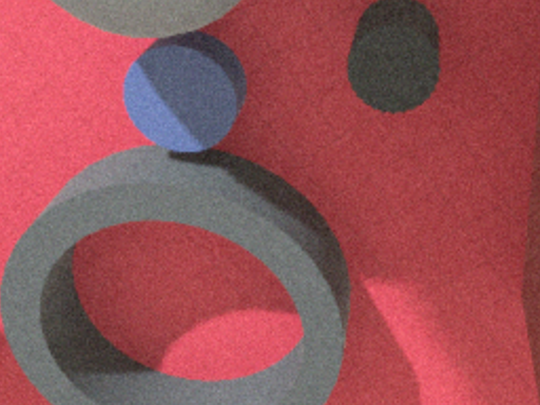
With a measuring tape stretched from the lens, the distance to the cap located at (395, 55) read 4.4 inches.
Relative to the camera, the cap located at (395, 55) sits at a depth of 4.4 inches.
